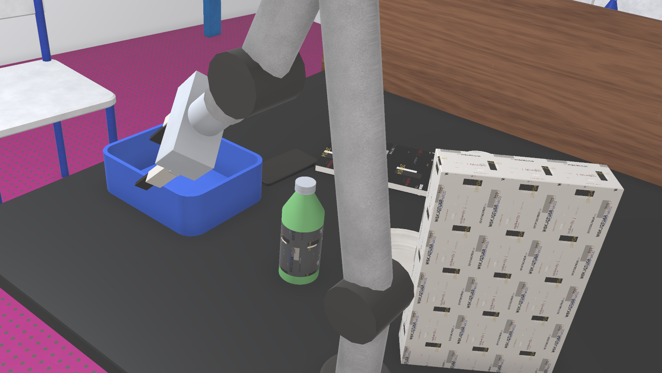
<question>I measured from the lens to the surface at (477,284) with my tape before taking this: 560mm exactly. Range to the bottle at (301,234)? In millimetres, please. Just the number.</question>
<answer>668</answer>
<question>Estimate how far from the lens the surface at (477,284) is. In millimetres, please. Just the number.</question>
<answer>560</answer>
